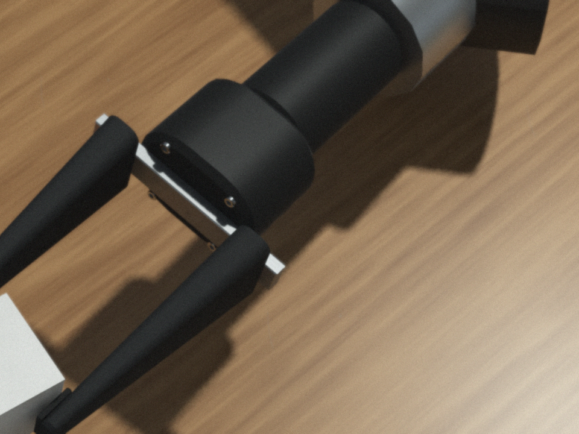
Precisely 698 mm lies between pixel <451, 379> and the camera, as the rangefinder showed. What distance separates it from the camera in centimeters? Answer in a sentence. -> You said it's 69.8 cm.
